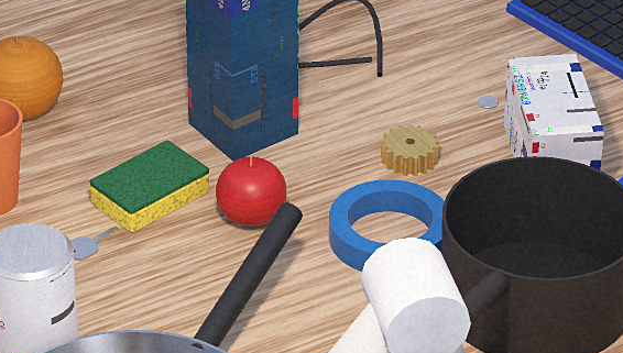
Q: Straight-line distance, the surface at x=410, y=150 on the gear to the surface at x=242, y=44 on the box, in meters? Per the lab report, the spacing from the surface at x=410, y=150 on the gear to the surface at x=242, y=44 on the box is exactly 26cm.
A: 0.26
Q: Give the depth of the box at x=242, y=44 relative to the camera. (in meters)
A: 3.24
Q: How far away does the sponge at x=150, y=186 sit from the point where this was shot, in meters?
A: 3.24
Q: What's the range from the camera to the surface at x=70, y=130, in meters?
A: 3.39
